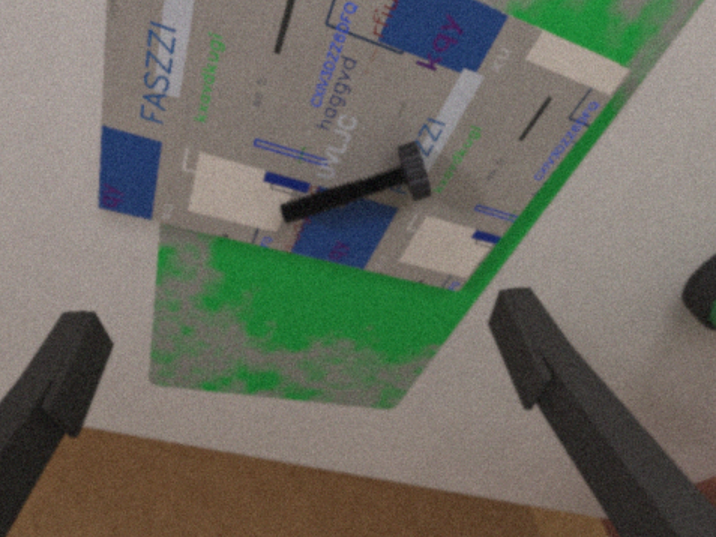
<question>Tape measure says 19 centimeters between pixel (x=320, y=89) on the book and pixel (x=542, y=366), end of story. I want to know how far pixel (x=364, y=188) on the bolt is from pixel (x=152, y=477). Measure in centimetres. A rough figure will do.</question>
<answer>63 centimeters</answer>
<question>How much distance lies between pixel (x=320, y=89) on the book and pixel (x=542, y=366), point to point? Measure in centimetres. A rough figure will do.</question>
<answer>19 centimeters</answer>
